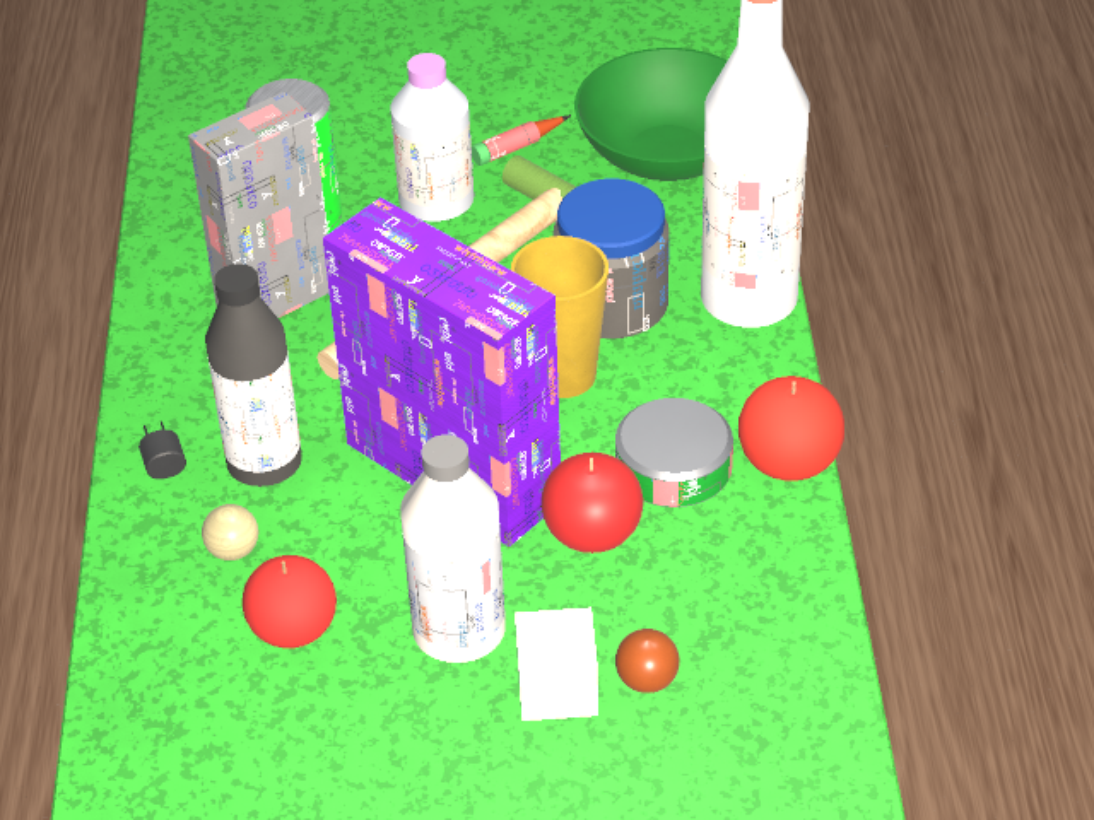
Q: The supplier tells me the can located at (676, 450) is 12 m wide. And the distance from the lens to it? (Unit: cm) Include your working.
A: 12 m can't be right, so I'll go by the picture.
Actual span ≈ 8.3 cm
Edge pixels: (616, 452), (732, 452)
Apparent span = 732 - 616 = 116 px
Focal length ≈ 2410 px
Depth = focal length * actual span / apparent span = 2410 * 8.3 / 116 = 172.4 cm
